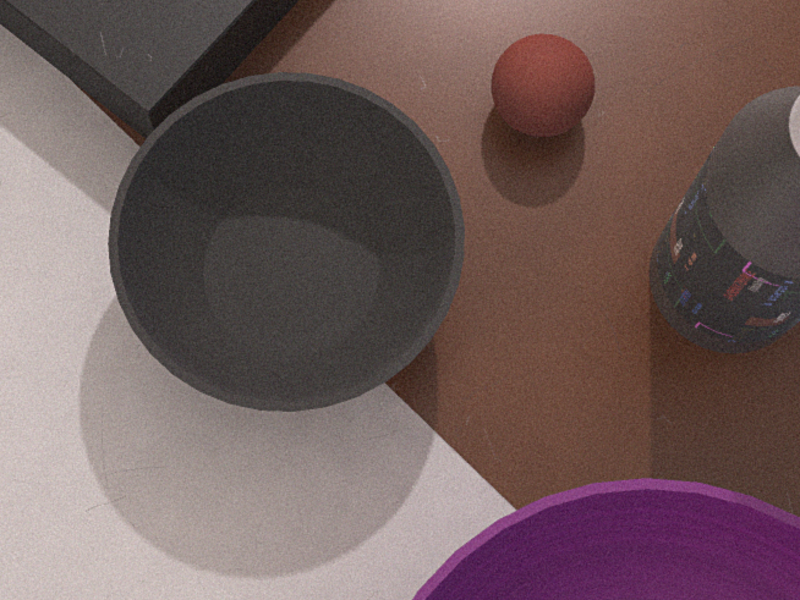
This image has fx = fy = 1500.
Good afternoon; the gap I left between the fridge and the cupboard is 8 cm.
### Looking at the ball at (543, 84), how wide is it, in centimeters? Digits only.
3.5

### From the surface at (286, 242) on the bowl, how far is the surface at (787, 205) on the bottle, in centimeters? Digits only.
17.8

